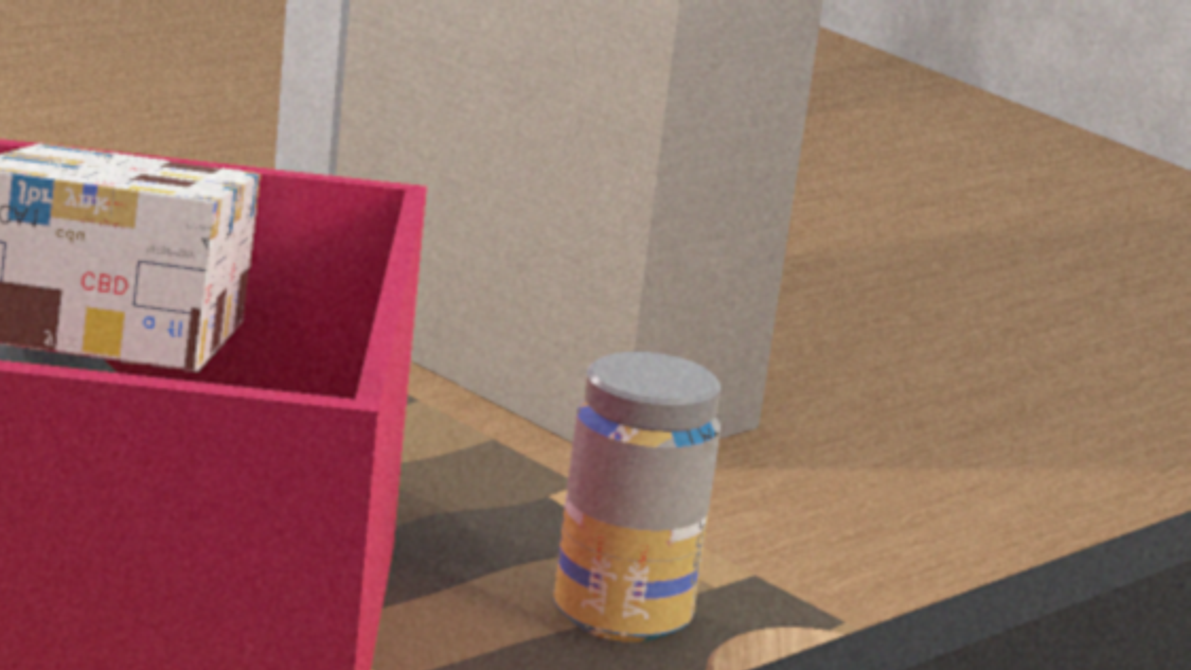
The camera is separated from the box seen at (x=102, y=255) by 993 mm.
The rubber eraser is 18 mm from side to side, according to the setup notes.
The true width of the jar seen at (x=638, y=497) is 60 mm.
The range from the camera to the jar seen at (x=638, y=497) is 1136 mm.
